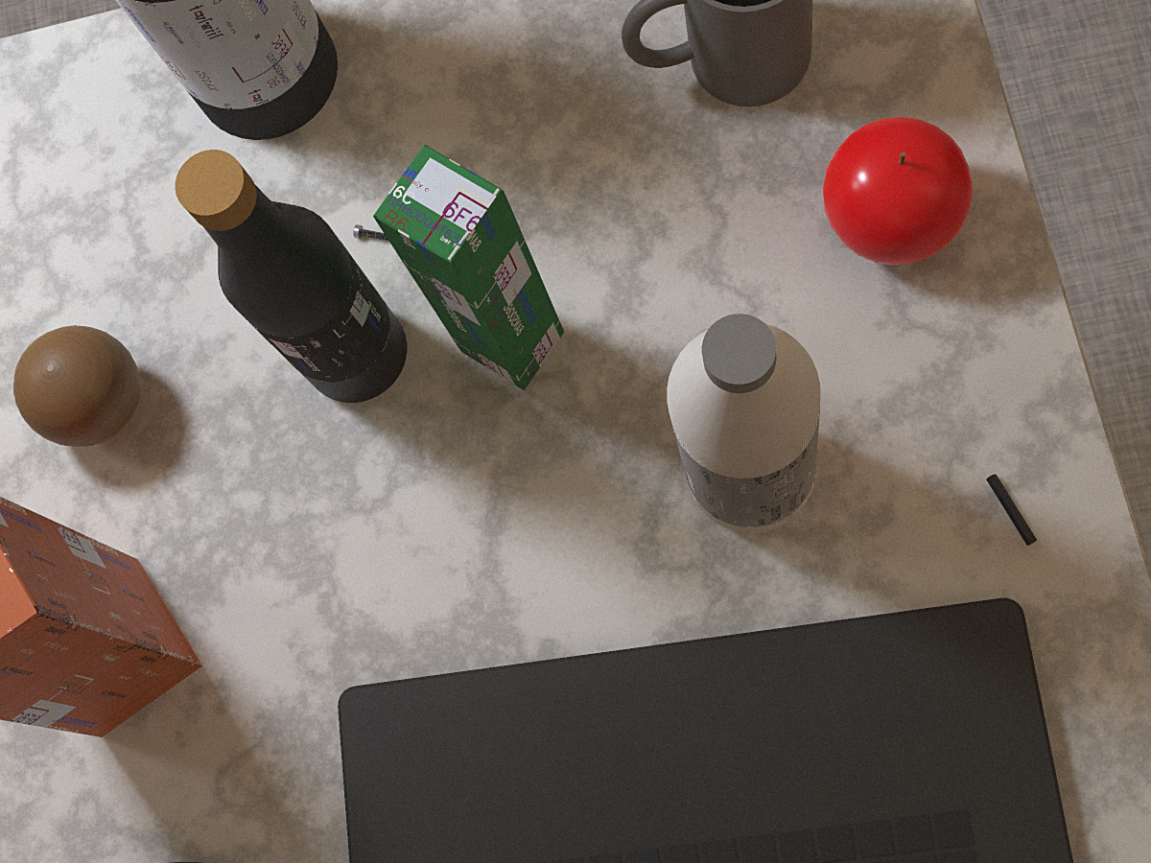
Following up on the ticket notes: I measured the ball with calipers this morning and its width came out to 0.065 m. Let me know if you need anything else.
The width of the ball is 0.065 m.
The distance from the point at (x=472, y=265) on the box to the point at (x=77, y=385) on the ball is 0.258 m.
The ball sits 0.827 m from the camera.
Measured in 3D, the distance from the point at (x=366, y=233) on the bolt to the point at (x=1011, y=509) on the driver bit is 0.385 m.
